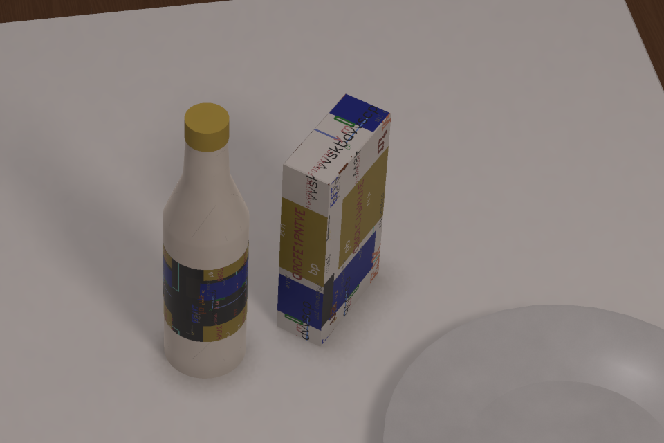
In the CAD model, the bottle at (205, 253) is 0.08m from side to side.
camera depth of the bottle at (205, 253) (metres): 2.28
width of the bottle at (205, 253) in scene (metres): 0.08
